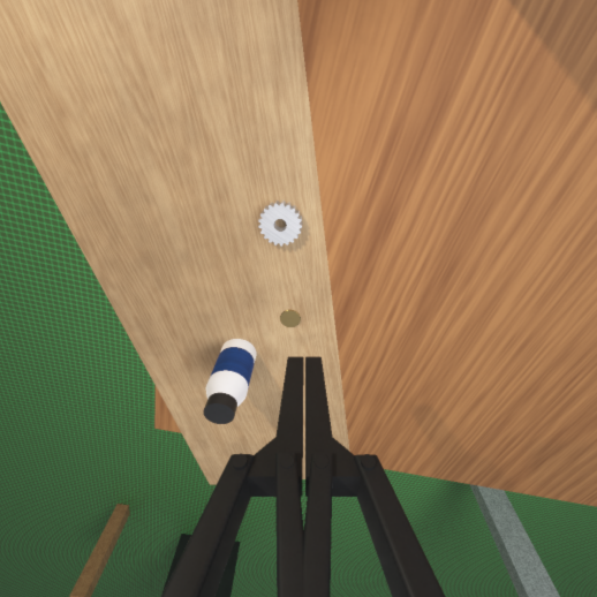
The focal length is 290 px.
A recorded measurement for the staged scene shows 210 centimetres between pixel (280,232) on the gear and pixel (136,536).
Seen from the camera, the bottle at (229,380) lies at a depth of 23 centimetres.
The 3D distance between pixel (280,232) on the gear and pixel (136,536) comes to 210 centimetres.
